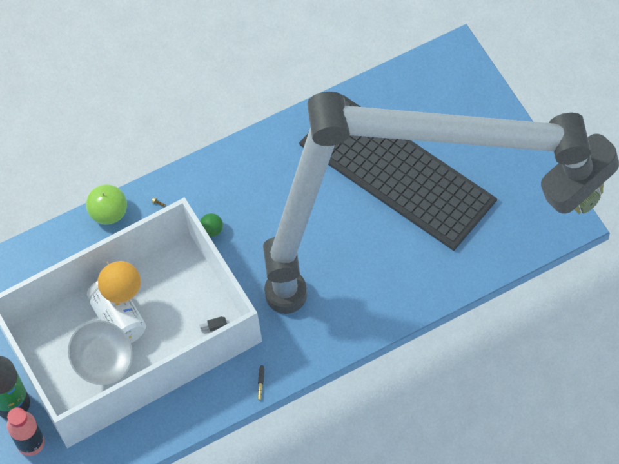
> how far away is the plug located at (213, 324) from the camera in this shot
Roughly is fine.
approx. 3.2 metres
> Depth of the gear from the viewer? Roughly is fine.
approx. 3 metres
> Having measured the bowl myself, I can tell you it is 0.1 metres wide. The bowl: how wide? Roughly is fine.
0.1 metres
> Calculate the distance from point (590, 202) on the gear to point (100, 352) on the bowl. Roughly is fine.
approx. 0.8 metres
